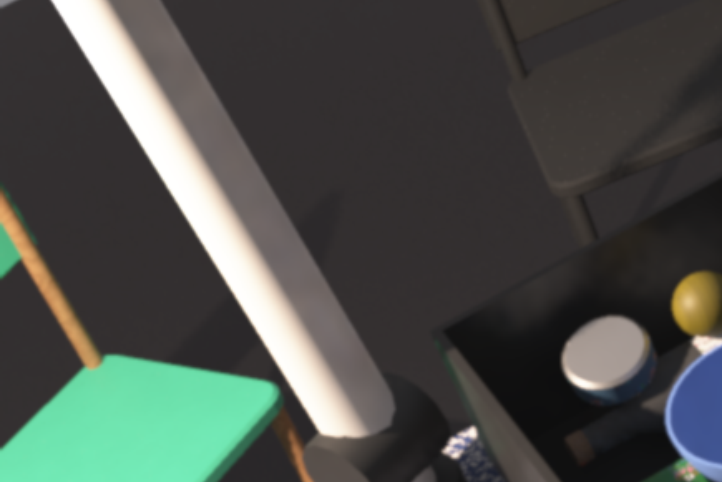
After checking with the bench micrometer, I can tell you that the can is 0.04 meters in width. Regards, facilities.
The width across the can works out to 0.04 meters.
